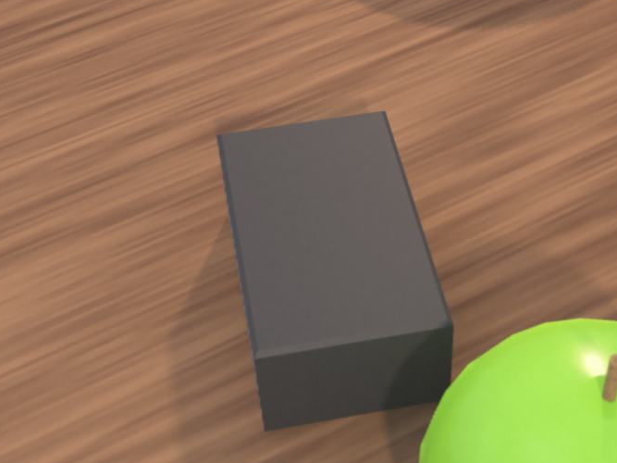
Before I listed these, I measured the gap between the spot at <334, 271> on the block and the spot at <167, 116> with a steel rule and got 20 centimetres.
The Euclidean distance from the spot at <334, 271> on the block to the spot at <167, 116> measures 20 centimetres.
